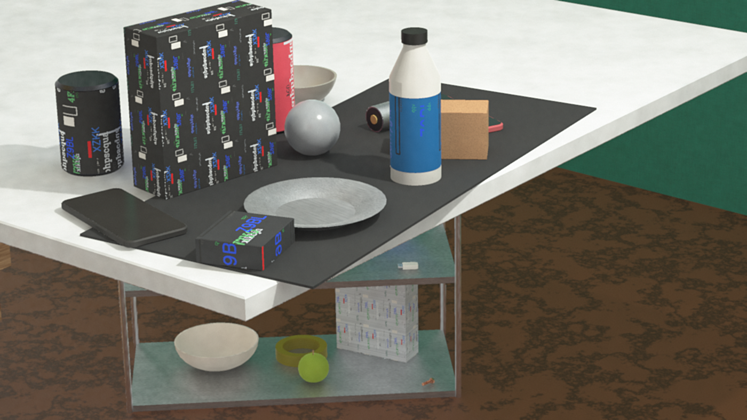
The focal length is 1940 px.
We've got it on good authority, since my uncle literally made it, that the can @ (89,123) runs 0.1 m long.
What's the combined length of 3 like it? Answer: 0.3 m
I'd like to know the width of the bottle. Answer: 0.05 m
